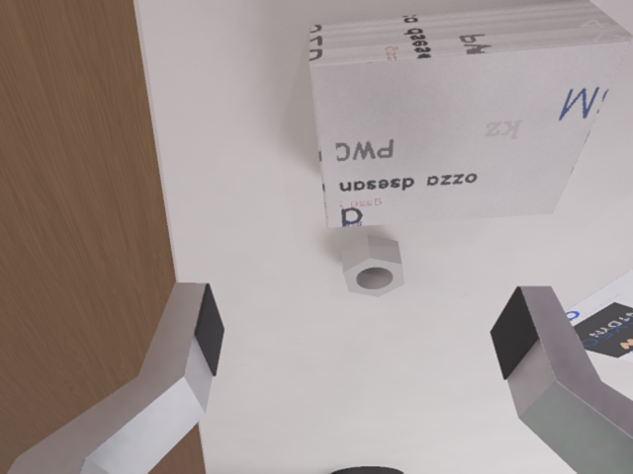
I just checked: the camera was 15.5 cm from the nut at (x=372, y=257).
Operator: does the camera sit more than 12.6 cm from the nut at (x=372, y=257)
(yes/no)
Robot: yes
